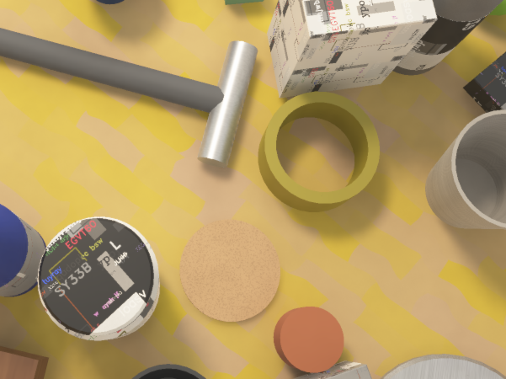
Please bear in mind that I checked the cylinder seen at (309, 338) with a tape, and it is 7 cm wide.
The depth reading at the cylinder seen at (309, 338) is 79 cm.
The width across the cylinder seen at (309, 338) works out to 7 cm.
